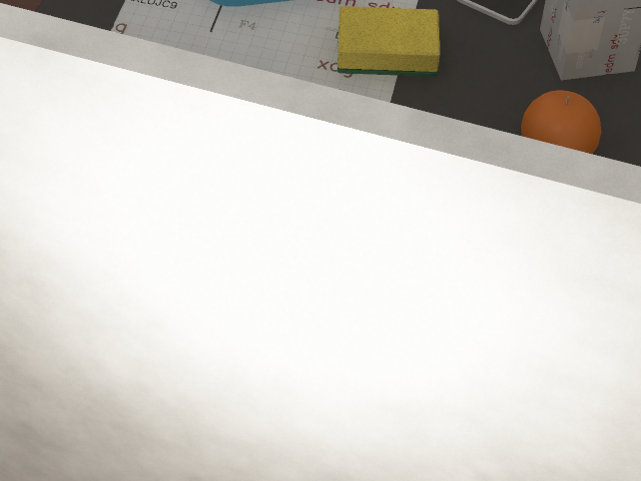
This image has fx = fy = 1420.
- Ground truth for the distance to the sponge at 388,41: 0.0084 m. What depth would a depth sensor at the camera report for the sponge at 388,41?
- I think there's been a mix-up: it looks like 1.39 m, not 0.0084 m.
